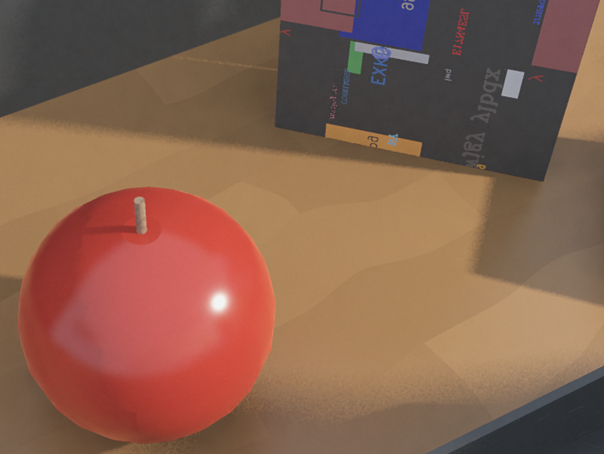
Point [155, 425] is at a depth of 23.6 cm.
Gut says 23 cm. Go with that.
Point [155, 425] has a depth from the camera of 23.6 cm.
